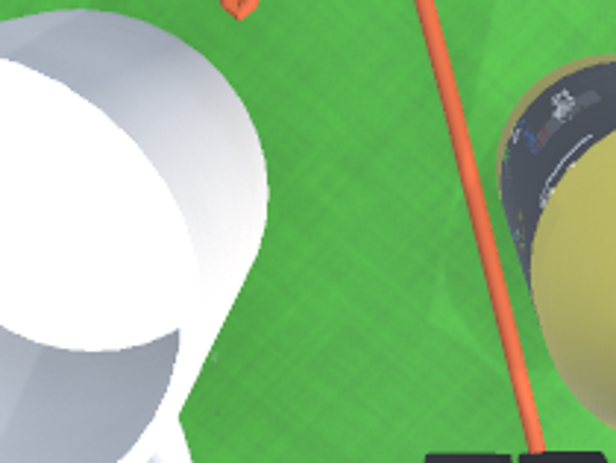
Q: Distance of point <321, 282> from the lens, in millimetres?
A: 263
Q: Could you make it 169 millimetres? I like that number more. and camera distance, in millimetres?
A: 263
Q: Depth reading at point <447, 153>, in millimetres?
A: 254
